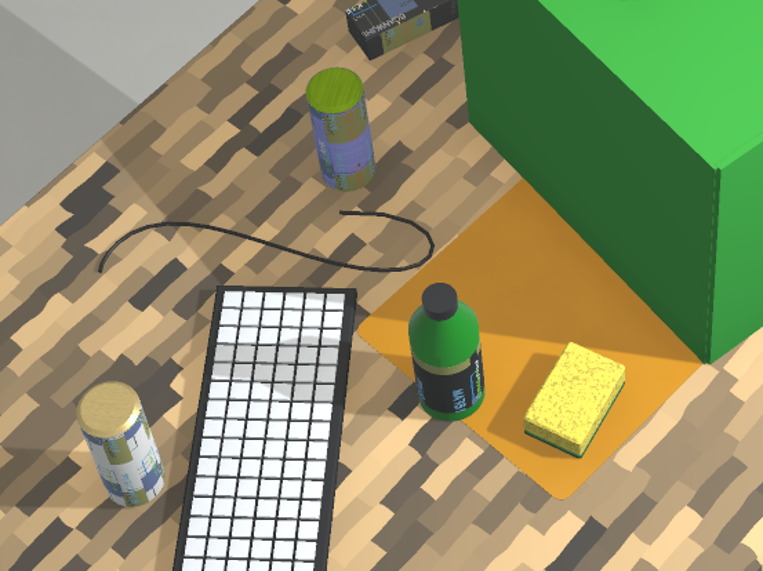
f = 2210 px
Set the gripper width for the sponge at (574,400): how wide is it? 0.06 m
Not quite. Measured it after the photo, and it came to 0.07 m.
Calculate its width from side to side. 0.07 m
